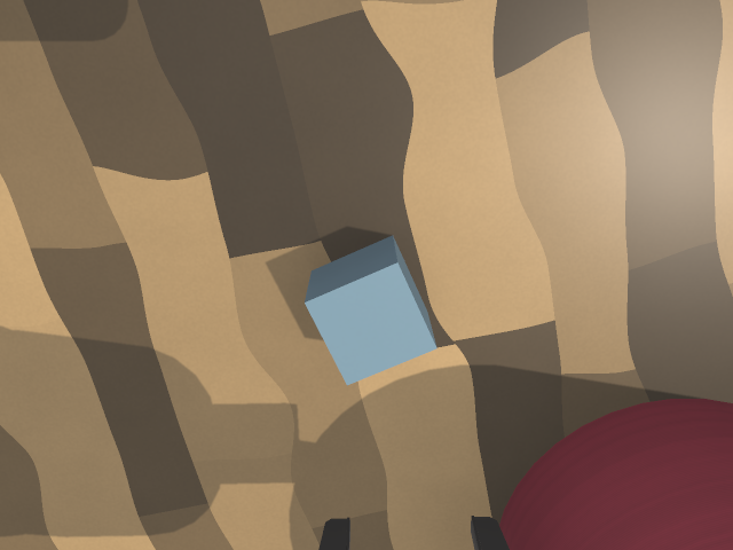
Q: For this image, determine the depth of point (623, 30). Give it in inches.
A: 5.3
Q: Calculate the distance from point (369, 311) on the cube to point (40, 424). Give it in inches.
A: 3.5
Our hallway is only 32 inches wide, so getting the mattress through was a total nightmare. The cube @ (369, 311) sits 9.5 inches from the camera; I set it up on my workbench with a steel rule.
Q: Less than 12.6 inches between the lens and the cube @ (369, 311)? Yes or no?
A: Yes.
